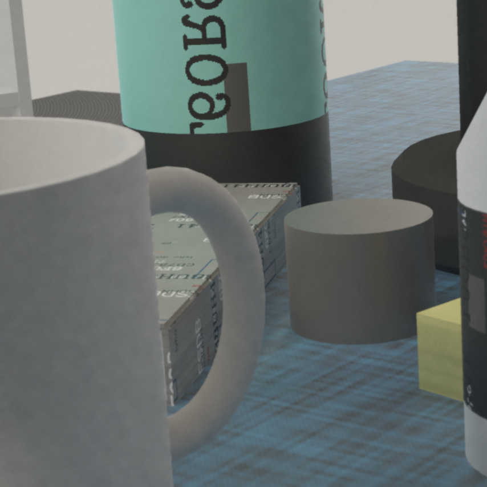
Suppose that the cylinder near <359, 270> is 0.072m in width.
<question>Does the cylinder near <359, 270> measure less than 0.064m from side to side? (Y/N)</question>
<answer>N</answer>
